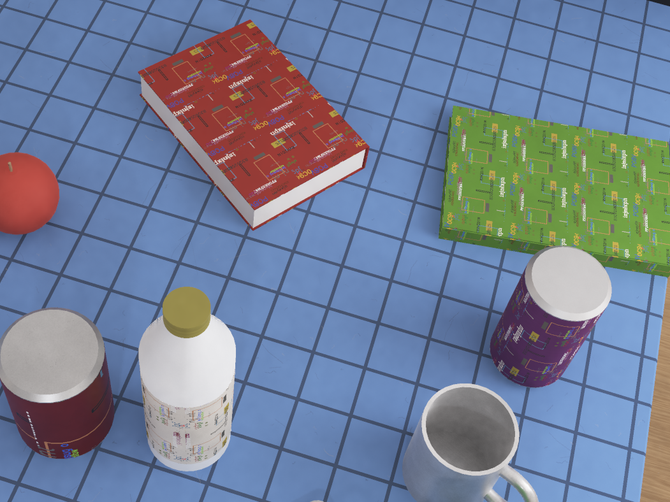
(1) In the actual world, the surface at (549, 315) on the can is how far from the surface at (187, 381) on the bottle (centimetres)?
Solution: 27.3 centimetres
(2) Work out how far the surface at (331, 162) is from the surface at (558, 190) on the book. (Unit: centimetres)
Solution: 21 centimetres
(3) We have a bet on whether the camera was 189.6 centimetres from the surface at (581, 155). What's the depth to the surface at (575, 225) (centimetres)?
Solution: 94.8 centimetres
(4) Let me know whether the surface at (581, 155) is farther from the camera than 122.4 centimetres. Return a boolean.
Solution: false
